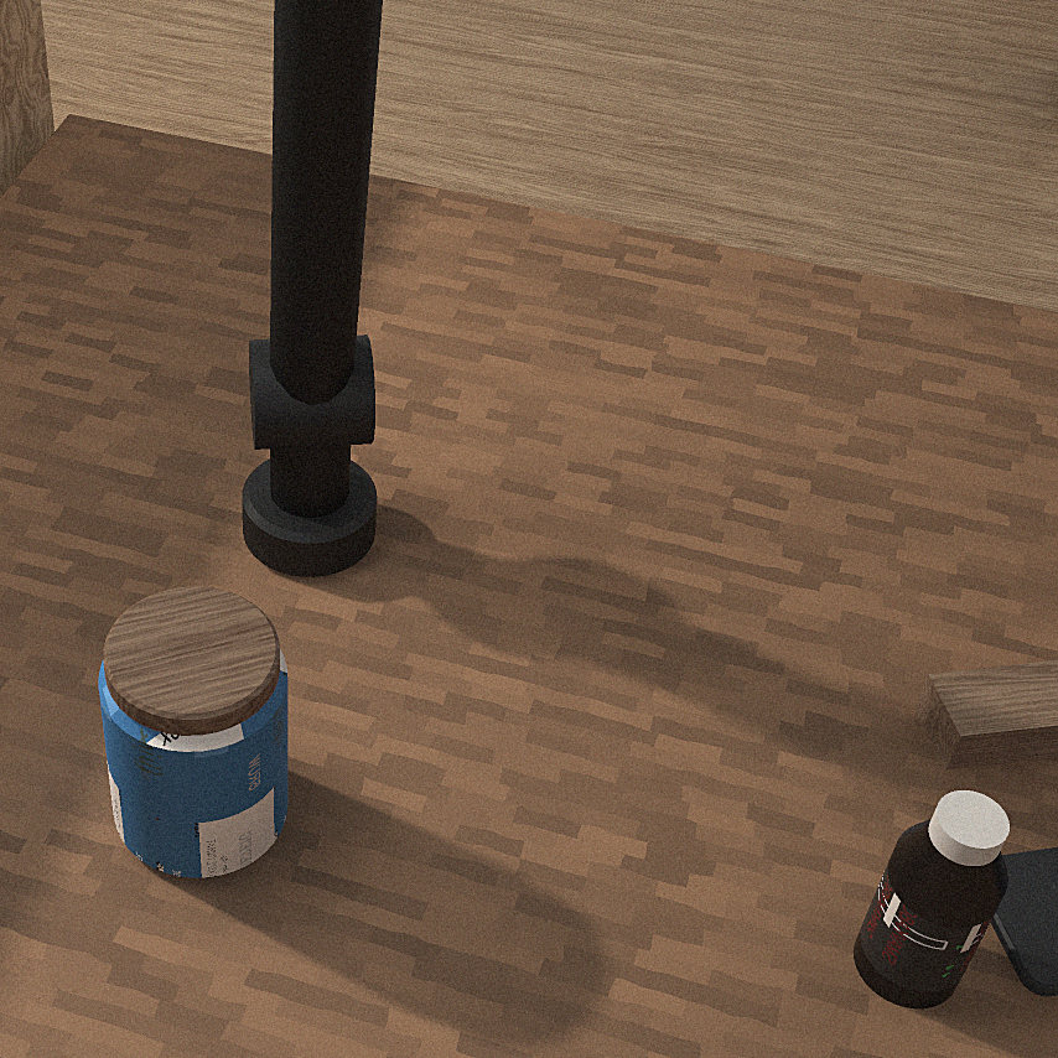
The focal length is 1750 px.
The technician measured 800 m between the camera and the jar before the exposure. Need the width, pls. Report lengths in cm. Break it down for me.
800 m can't be right, so I'll go by the picture.
Depth ≈ 79.8 cm
Edges: (104, 732), (286, 732)
Apparent size = 286 − 104 = 182 px
Real size = depth × apparent size ÷ focal length = 79.8 × 182 ÷ 1750 = 8.3 cm
